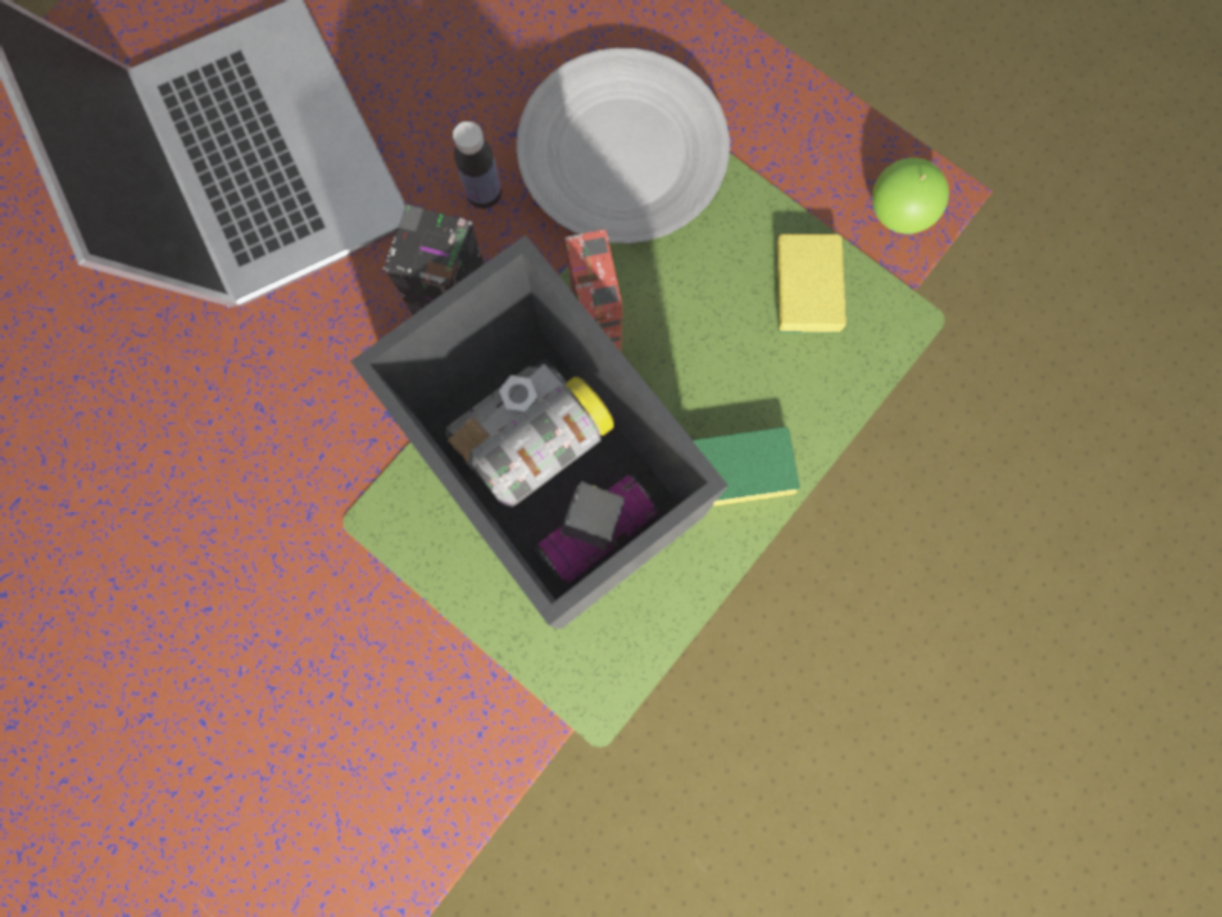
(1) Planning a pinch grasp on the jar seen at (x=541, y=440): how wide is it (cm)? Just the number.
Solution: 6.2
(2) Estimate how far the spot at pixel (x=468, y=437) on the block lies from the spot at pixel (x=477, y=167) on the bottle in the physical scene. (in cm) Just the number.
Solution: 32.5
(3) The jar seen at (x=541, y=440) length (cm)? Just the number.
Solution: 12.9
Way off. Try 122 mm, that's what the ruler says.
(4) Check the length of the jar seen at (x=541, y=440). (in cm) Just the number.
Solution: 12.2
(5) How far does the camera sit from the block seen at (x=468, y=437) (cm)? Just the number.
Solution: 83.9
